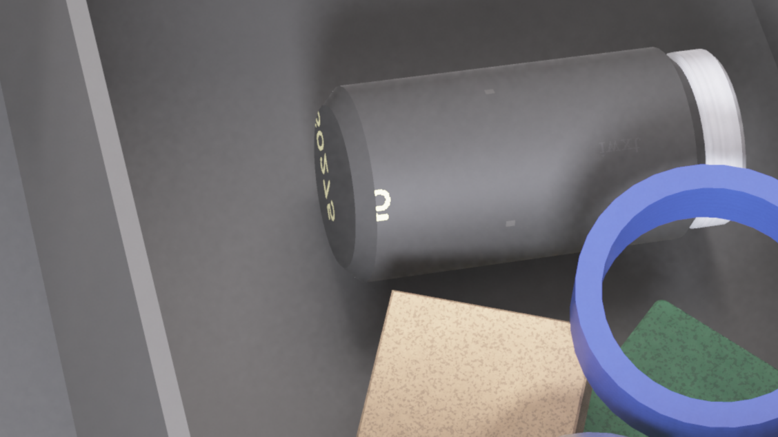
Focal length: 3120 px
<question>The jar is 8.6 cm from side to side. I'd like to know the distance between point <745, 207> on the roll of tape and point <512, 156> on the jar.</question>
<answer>10.7 cm</answer>
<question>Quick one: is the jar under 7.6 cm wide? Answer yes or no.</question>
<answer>No</answer>
